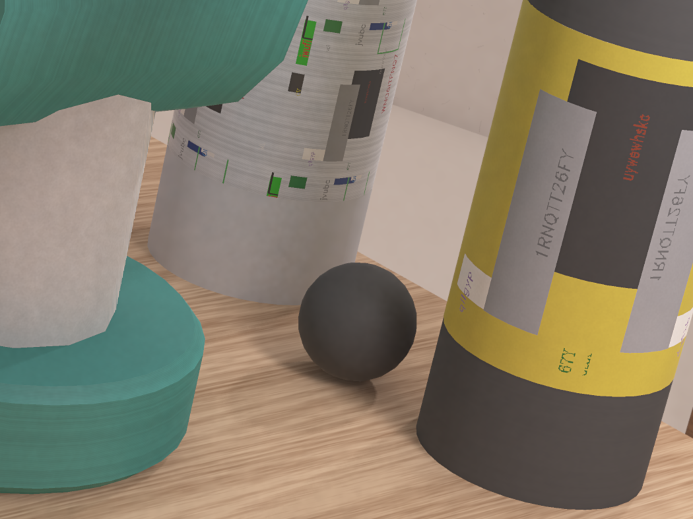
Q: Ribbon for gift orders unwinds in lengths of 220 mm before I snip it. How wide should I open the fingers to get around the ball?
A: 39 mm
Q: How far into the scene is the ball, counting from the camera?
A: 874 mm
